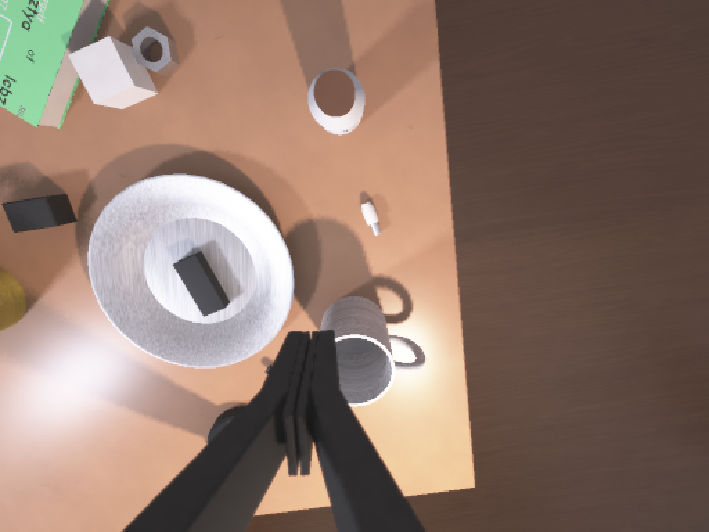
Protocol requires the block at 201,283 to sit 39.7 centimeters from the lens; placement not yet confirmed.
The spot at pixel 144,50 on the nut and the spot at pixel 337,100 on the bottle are 20.9 centimeters apart.
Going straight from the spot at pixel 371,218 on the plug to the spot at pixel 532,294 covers 90.1 centimeters.
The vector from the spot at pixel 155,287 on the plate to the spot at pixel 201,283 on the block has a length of 6.2 centimeters.
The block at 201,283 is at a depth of 38.7 centimeters.
